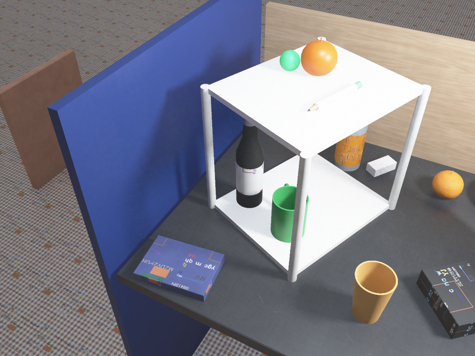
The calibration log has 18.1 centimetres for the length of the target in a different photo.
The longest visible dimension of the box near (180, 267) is 15.4 centimetres.
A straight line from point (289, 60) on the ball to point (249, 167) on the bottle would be 23.4 centimetres long.
